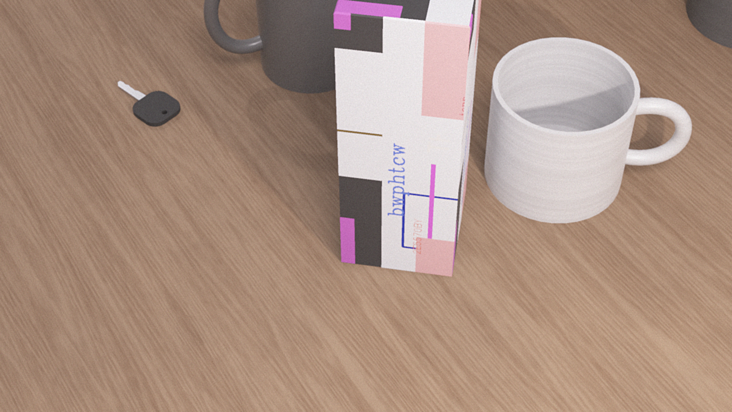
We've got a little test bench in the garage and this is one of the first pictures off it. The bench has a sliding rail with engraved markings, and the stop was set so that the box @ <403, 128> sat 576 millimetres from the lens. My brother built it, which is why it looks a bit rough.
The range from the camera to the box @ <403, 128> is 576 millimetres.
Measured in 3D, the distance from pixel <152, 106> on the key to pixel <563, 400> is 309 millimetres.
